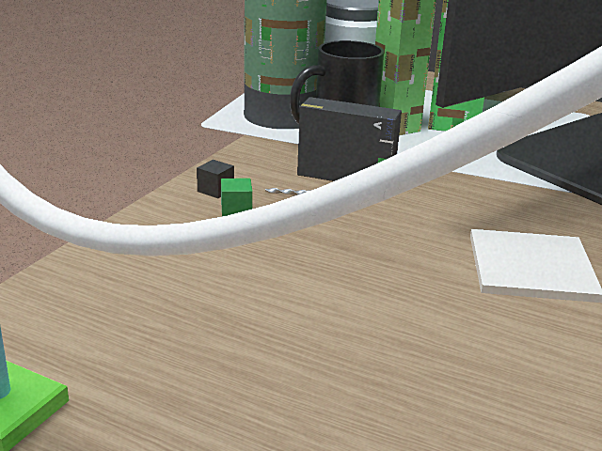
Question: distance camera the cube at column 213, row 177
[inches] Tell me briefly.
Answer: Somewhere near 28.5 in.

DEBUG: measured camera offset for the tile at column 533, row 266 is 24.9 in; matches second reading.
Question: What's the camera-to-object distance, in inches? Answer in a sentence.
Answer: The answer is 24.9 in.

